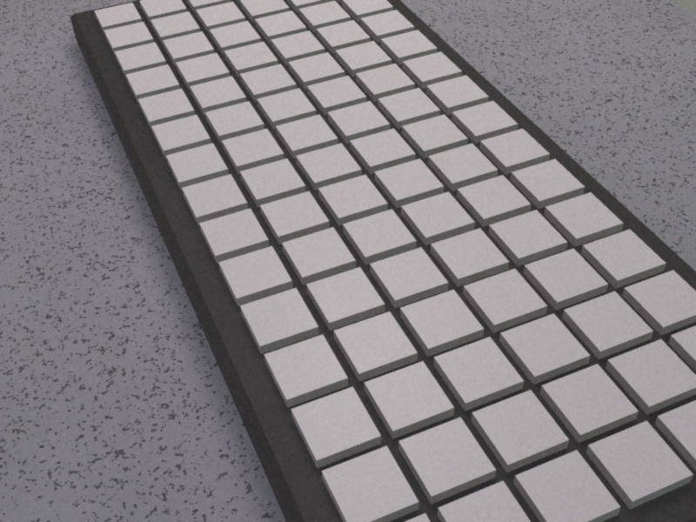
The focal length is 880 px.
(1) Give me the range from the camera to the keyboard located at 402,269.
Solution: approx. 9.6 in
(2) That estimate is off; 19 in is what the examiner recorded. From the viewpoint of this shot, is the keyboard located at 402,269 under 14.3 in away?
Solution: no
